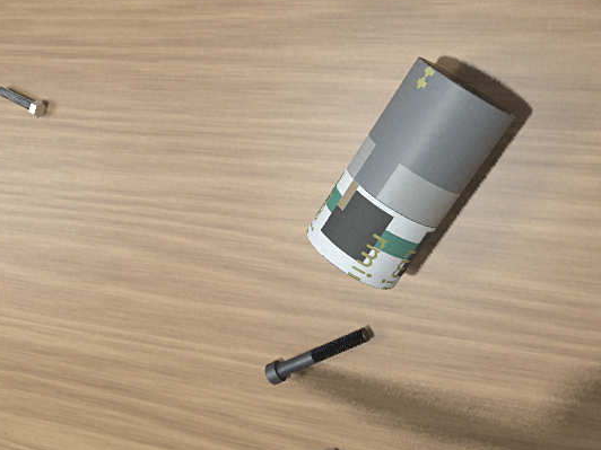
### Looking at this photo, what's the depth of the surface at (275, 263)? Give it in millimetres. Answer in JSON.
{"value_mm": 214}

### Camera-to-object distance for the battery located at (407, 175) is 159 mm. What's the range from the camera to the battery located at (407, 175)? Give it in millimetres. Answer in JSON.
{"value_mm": 159}

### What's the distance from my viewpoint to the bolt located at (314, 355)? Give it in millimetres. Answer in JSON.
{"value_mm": 193}

